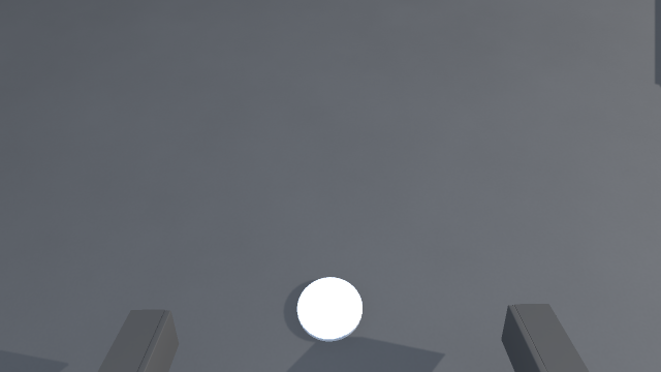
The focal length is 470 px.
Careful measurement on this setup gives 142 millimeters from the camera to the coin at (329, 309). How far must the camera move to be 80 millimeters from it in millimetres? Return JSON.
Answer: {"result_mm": 62}
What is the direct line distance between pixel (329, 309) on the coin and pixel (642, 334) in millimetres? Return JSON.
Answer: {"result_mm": 89}
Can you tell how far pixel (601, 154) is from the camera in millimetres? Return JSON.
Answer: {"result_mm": 174}
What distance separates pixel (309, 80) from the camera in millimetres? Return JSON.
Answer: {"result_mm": 209}
